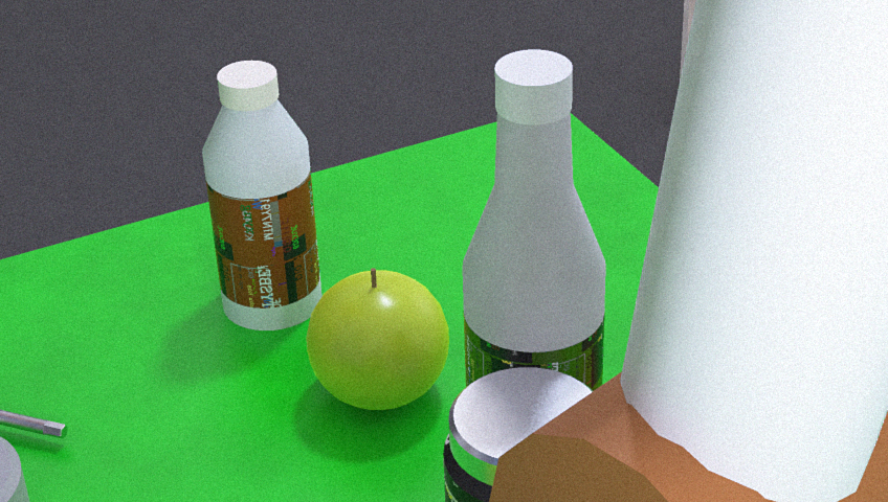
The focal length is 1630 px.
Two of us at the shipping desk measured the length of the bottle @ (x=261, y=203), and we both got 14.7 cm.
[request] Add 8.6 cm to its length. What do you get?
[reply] 23.3 cm
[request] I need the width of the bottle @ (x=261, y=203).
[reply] 5.4 cm
